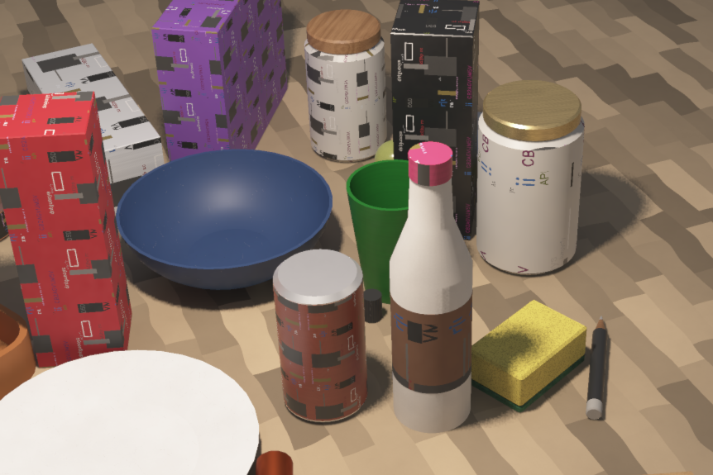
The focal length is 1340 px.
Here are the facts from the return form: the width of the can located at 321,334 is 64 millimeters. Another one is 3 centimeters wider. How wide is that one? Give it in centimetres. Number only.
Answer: 9.4
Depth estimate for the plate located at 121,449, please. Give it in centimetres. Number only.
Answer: 99.8
